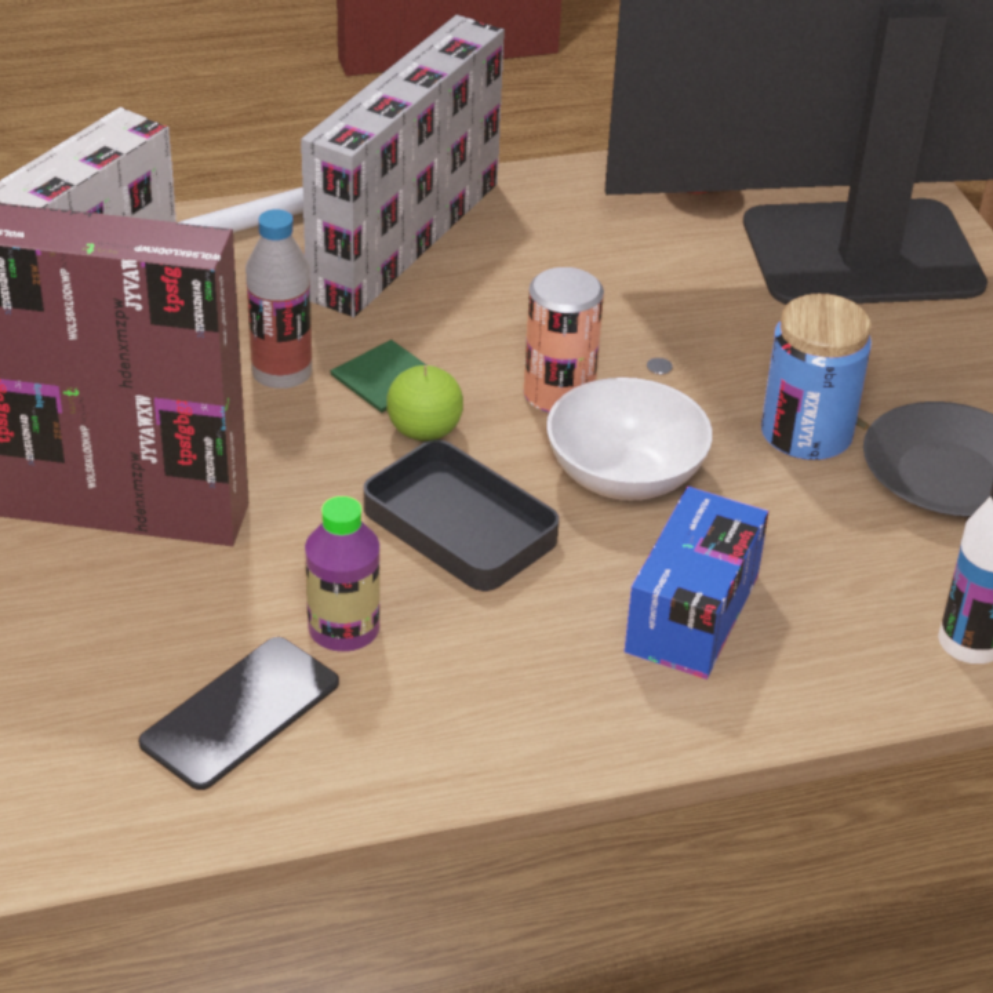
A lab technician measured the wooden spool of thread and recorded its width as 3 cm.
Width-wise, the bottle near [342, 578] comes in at 6 cm.
